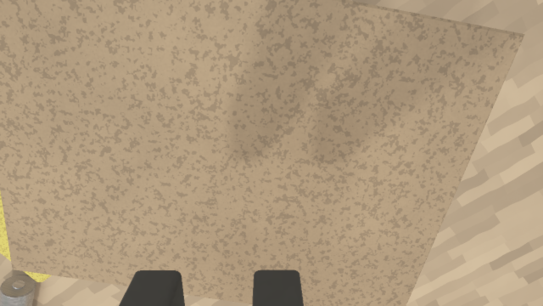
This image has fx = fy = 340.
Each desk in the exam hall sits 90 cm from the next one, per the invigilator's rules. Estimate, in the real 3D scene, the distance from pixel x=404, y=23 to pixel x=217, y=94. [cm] ~5.6 centimeters.
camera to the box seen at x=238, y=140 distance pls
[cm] ~10.5 centimeters.
